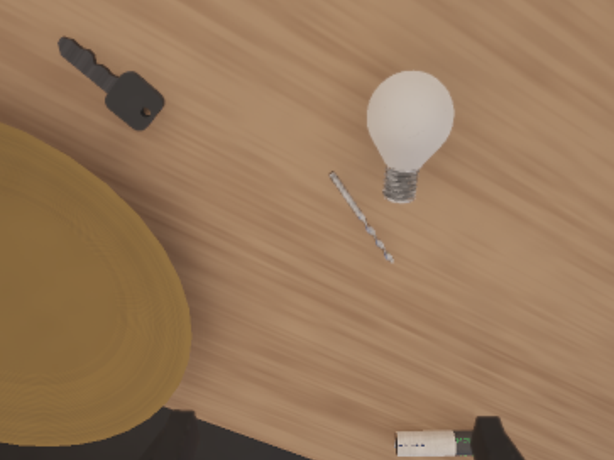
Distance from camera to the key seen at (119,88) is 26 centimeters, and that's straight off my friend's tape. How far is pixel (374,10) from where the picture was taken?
24 centimeters
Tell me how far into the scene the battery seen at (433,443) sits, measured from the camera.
35.6 centimeters
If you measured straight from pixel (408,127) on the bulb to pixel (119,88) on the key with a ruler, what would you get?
14.9 centimeters
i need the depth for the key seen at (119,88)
26 centimeters
